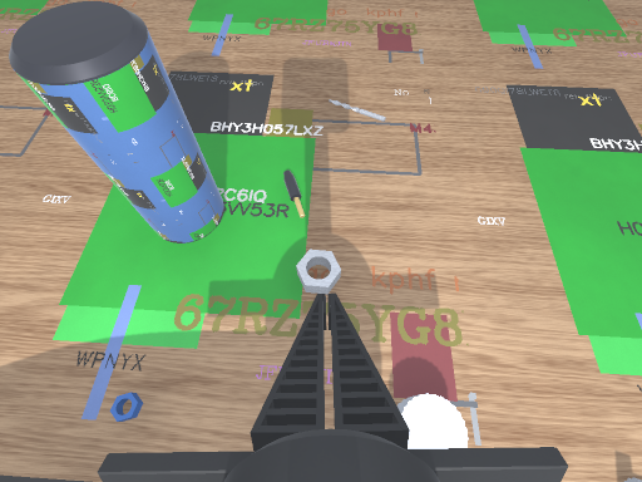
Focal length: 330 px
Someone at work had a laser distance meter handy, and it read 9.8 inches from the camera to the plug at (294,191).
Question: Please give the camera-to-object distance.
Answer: 9.8 inches

